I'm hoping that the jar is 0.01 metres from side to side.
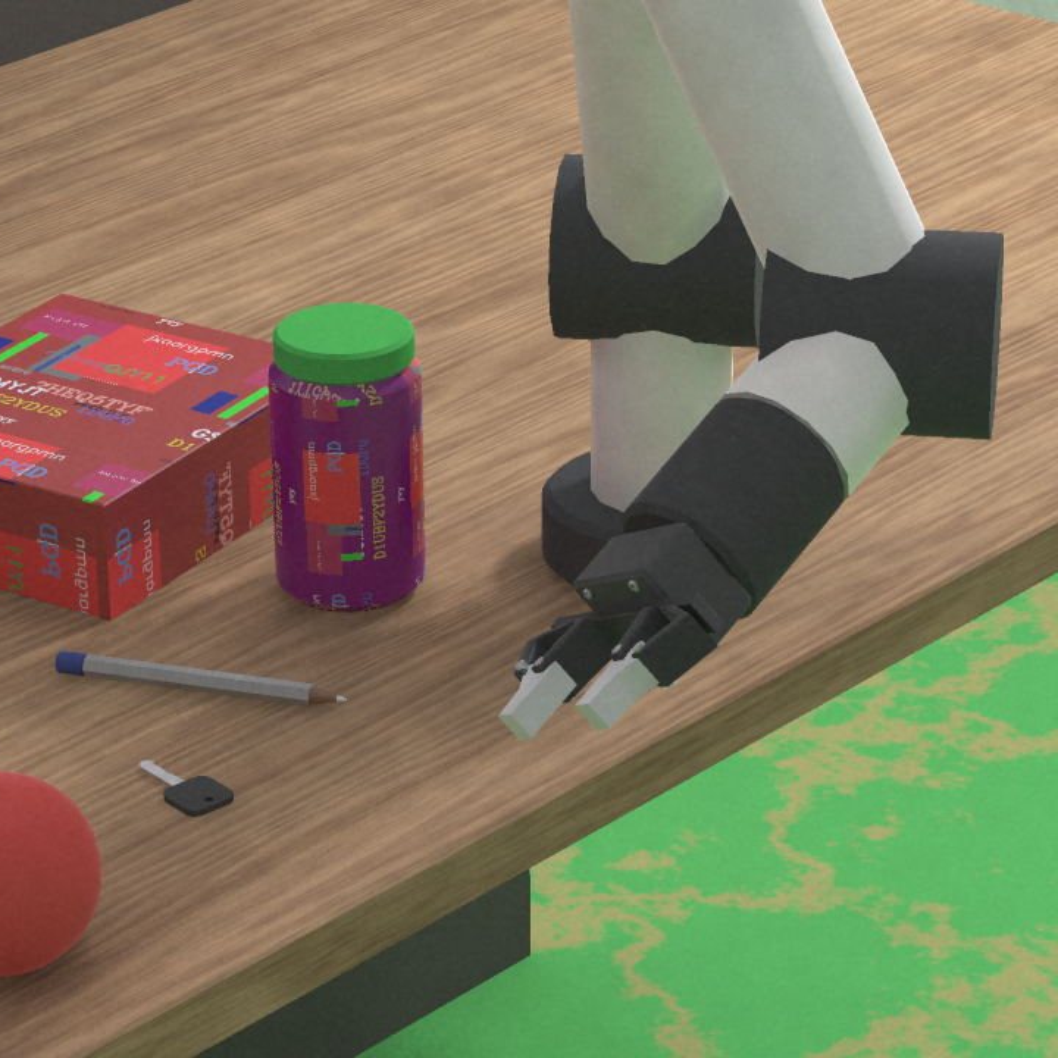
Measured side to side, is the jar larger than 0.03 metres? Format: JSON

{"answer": true}

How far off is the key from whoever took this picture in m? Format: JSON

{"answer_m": 1.66}

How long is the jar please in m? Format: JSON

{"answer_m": 0.14}

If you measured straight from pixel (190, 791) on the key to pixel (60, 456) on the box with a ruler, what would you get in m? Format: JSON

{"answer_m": 0.23}

